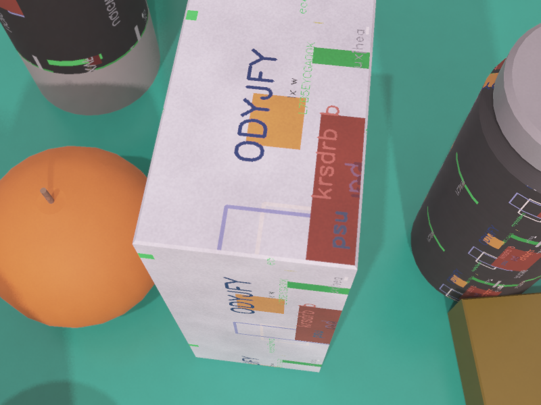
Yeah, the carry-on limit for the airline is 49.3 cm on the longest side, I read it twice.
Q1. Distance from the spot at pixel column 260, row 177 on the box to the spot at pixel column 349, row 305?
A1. 16.2 cm

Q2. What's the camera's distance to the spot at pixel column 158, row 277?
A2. 19.6 cm

